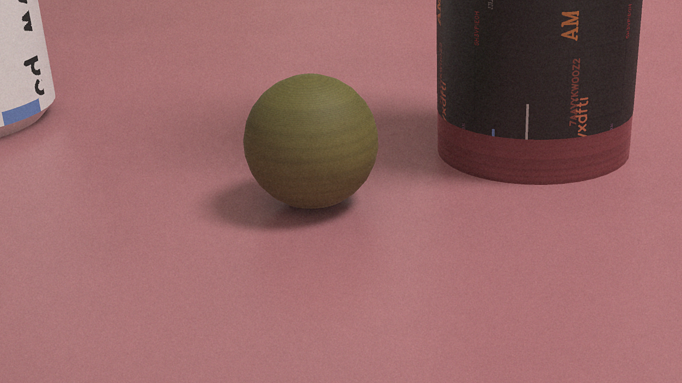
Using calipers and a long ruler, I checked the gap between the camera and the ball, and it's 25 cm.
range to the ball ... 25 cm
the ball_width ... 3.8 cm
